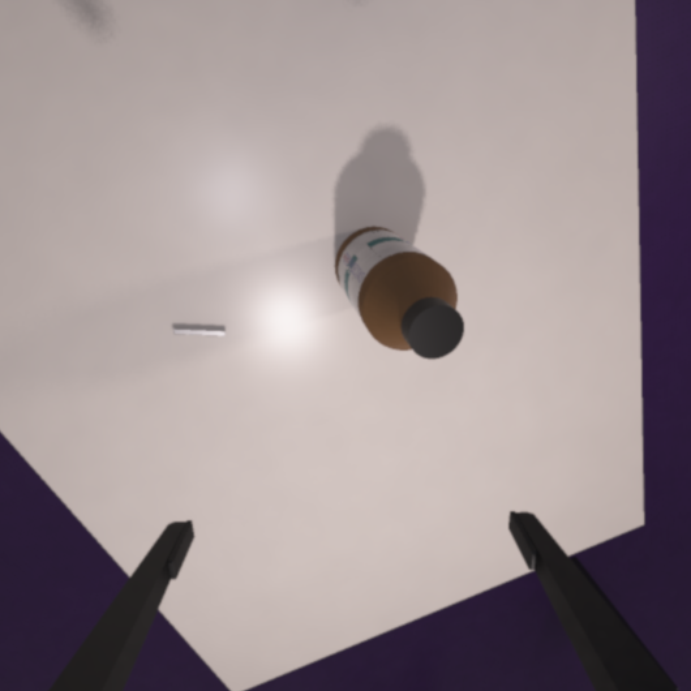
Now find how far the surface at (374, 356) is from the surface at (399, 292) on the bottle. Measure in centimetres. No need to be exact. roughly 15cm
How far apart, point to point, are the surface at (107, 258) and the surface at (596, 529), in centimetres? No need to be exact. roughly 59cm
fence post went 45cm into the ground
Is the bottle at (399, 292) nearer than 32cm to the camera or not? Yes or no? yes
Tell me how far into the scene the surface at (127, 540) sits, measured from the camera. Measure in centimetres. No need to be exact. roughly 42cm
